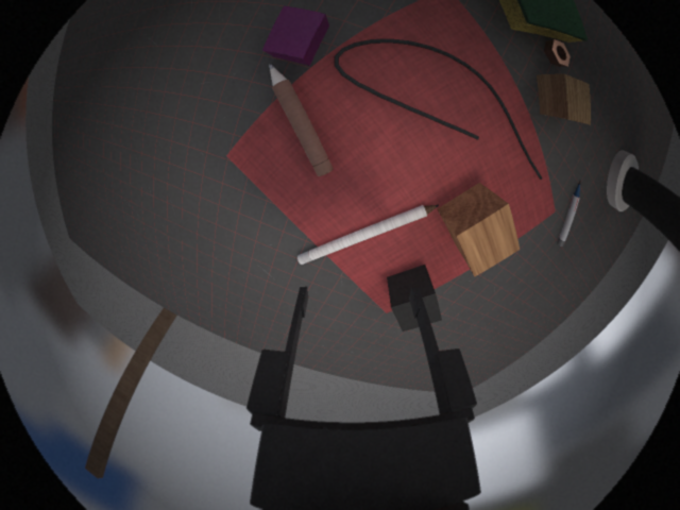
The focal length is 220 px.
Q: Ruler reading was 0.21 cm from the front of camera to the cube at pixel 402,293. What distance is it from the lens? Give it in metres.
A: That 0.21 cm doesn't fit this picture. I'd estimate 0.213 meters.
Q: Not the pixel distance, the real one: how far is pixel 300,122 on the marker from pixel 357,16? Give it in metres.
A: 0.106 meters
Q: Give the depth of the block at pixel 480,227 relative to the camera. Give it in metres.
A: 0.145 meters
